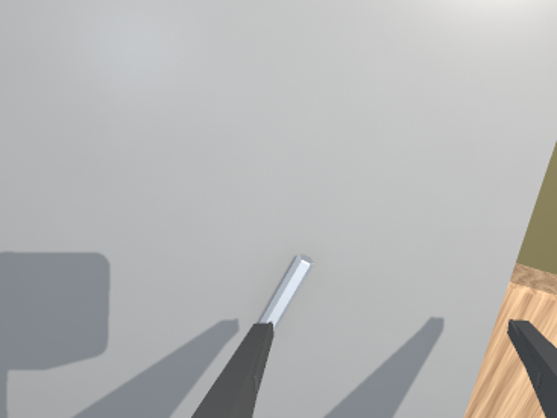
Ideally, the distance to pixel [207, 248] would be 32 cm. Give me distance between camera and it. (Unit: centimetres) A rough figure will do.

18

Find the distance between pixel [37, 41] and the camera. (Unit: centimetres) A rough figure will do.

16

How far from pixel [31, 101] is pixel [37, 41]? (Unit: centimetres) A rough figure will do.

2

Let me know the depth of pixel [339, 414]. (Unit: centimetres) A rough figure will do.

19

